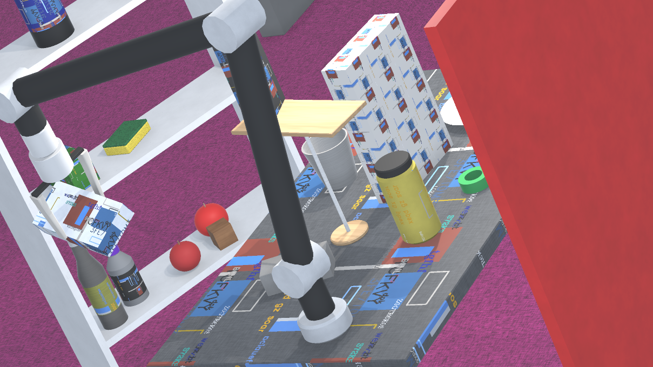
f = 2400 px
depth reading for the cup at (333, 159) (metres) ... 4.2
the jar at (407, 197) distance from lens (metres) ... 3.9
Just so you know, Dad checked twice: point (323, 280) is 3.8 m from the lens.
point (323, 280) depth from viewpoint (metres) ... 3.8
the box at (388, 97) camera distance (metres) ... 4.1
